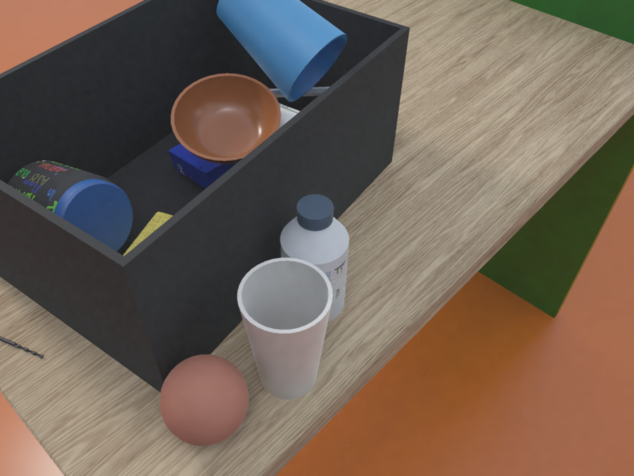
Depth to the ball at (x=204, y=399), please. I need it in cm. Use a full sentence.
The depth of the ball at (x=204, y=399) is 42.6cm.
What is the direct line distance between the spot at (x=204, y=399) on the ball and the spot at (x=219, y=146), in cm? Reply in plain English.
Straight-line distance, the spot at (x=204, y=399) on the ball to the spot at (x=219, y=146): 24.4cm.
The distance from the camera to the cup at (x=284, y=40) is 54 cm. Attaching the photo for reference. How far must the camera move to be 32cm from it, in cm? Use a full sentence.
That comes to 22cm.
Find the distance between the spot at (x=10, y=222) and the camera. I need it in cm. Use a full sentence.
The camera is separated from the spot at (x=10, y=222) by 46.3cm.
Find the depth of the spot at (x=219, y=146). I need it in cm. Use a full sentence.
In camera coordinates, the spot at (x=219, y=146) has a depth of 57.2cm.
